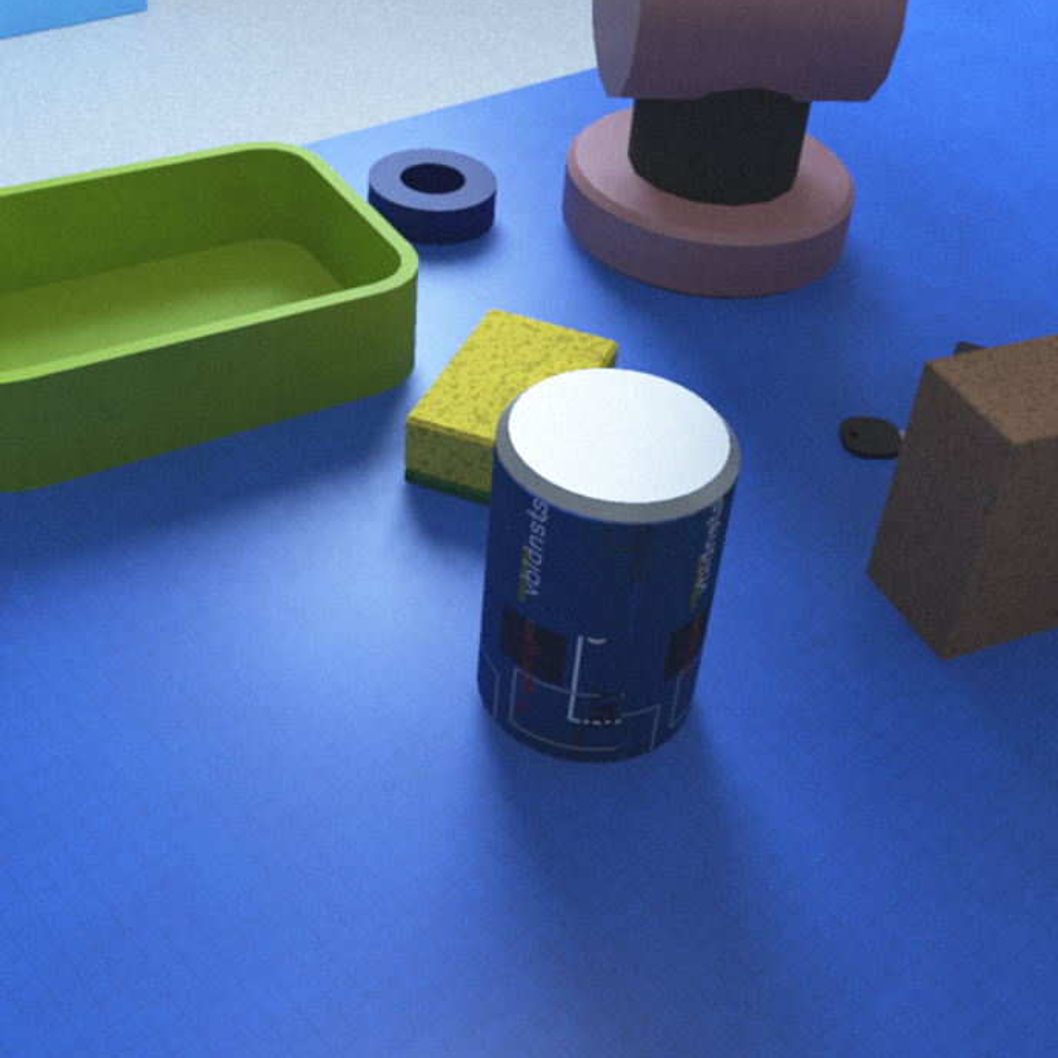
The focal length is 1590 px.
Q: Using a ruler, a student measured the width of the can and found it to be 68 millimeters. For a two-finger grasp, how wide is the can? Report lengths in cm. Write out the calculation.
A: True size ≈ 6.8 cm (as stated)
Answer: 6.8 cm
